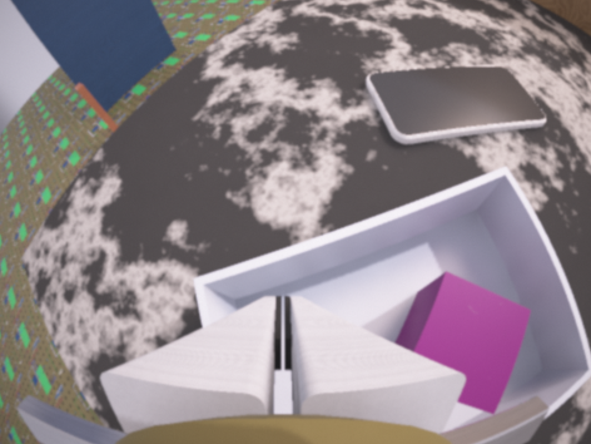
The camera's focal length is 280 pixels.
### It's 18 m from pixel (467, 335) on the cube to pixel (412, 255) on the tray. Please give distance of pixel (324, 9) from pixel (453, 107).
roughly 0.216 m

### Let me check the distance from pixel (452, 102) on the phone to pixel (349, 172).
roughly 0.102 m

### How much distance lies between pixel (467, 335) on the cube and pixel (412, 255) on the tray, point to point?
It looks closer to 0.063 m, so I'd double-check that 18 m.

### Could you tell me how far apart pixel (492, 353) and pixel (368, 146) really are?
roughly 0.143 m

